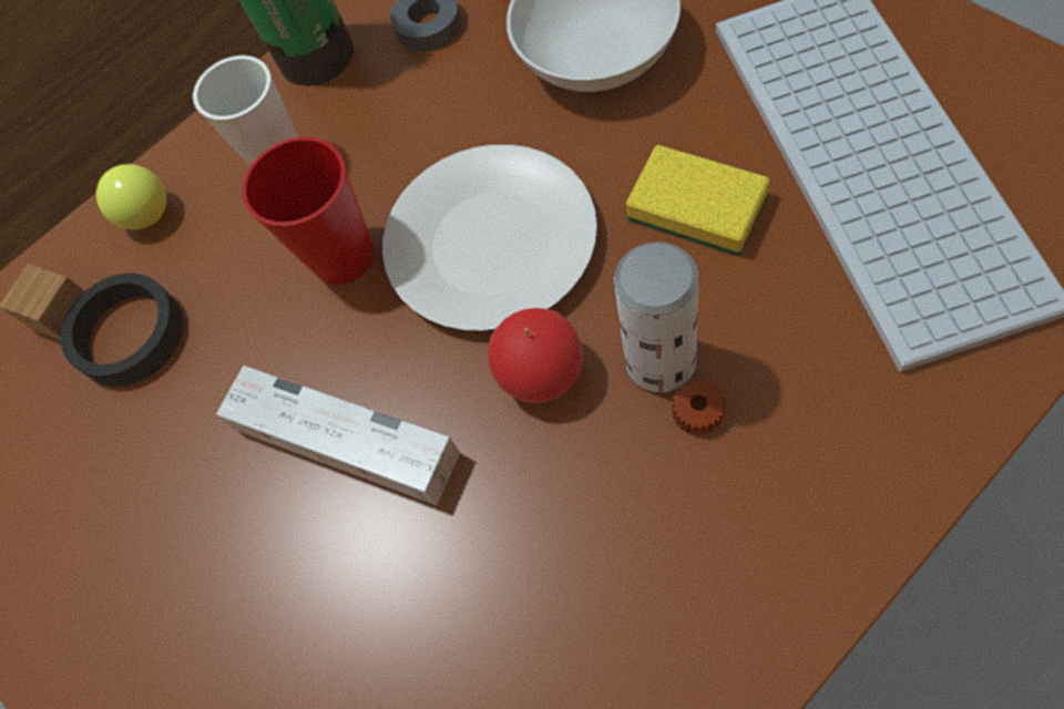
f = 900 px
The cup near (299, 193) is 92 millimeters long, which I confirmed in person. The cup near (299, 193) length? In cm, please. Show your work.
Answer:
Actual size = 9.2 cm (given)
There's nothing to calculate: the length is 9.2 cm.
